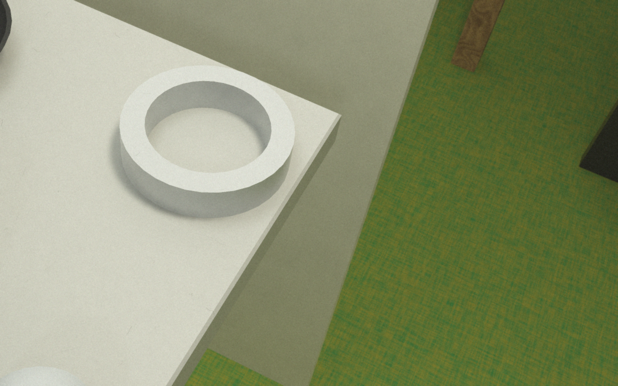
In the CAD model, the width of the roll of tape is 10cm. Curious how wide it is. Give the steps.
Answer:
Real size: about 10.0 cm (your figure)
There's nothing to calculate: the width is 10.0 cm.
